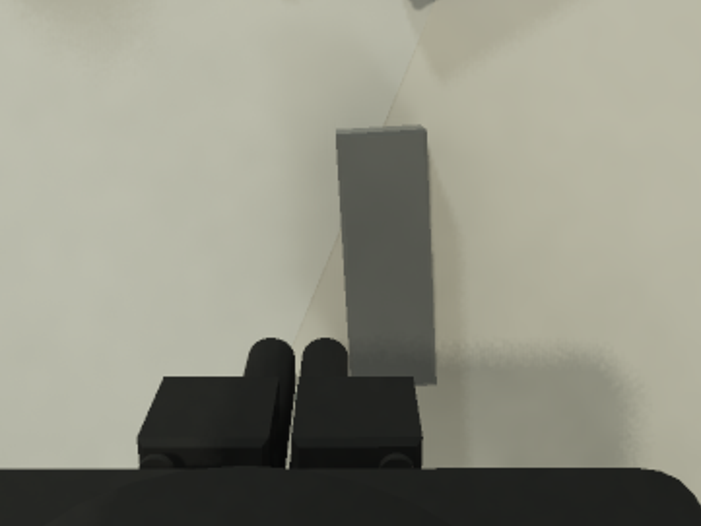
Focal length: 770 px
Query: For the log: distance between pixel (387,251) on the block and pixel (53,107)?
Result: 112 mm.
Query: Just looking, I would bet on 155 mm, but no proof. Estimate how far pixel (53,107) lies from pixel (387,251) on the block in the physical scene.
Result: 112 mm.
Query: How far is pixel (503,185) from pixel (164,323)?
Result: 119 mm.
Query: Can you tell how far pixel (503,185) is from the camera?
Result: 245 mm.
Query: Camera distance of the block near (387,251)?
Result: 228 mm.
